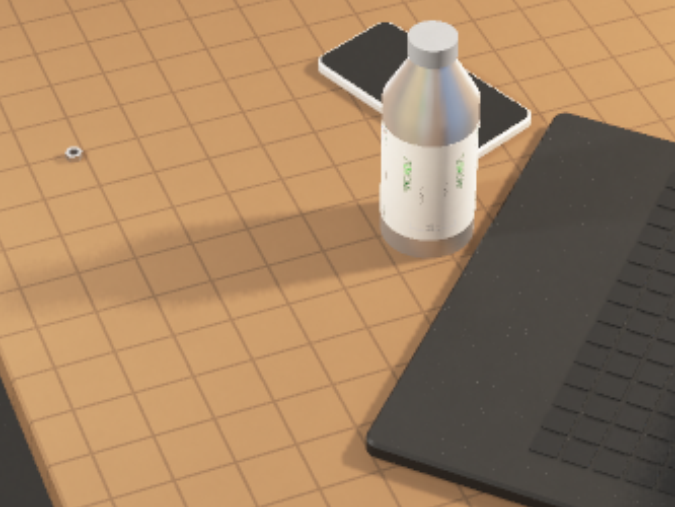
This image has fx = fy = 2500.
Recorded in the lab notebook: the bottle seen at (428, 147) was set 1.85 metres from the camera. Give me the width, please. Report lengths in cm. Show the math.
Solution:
Depth ≈ 185.0 cm (given)
Edges: (381, 138), (476, 139)
Span in pixels = sqrt((476 - 381)^2 + (139 - 138)^2) = 95 px
Physical span = depth * span in pixels / focal length = 185.0 * 95 / 2500 = 7.0 cm
